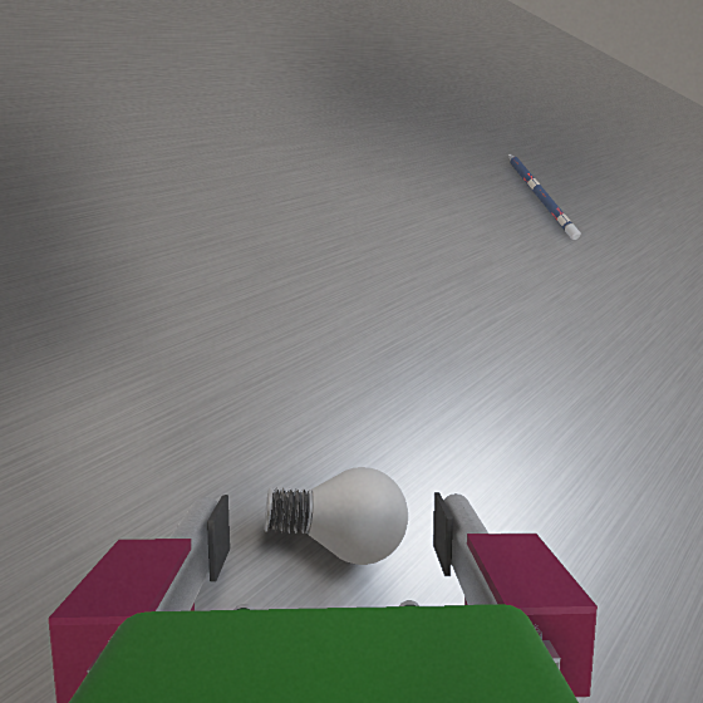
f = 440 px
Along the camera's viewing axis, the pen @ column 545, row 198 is 423 millimetres out.
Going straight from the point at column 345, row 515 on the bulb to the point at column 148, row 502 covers 83 millimetres.
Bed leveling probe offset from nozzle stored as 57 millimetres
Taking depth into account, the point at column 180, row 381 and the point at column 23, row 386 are 66 millimetres apart.
